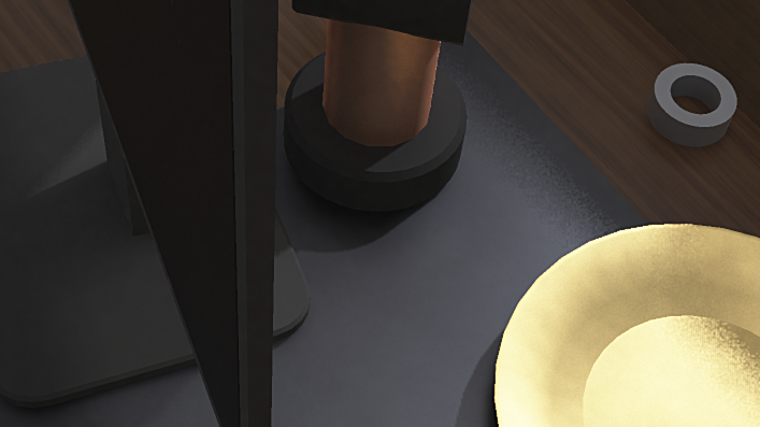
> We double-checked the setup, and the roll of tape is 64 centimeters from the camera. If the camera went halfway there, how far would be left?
32 centimeters
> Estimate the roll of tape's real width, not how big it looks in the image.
approx. 4 centimeters
